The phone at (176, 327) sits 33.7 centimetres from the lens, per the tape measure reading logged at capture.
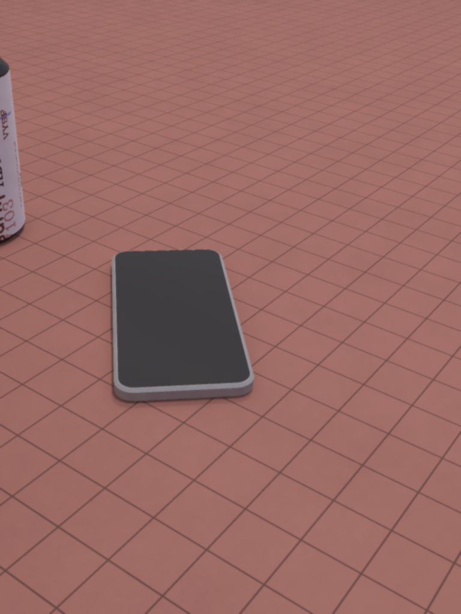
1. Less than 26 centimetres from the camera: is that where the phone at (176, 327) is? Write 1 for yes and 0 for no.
0
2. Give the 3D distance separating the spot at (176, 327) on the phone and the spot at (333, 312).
7.8 centimetres
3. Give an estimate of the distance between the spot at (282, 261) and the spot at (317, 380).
10.3 centimetres
